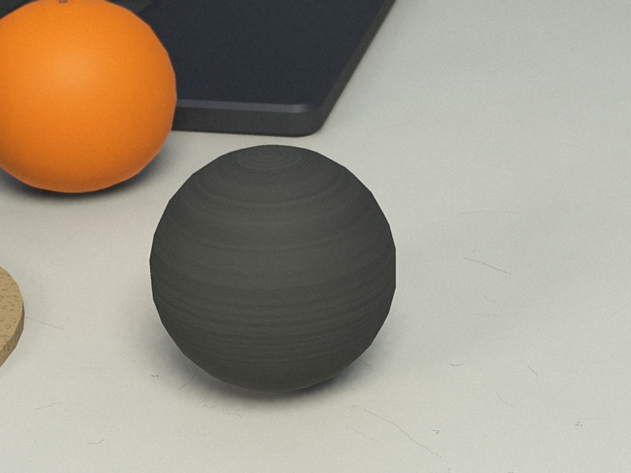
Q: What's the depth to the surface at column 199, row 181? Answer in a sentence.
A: I'd say 29.1 cm.
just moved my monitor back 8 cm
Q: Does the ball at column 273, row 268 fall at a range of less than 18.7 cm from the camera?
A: no
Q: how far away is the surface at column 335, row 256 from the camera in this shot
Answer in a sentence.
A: The surface at column 335, row 256 sits about 27.9 cm away.
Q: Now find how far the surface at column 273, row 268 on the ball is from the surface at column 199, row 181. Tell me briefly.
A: 2.9 cm
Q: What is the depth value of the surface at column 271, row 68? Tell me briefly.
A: Somewhere near 48.8 cm.
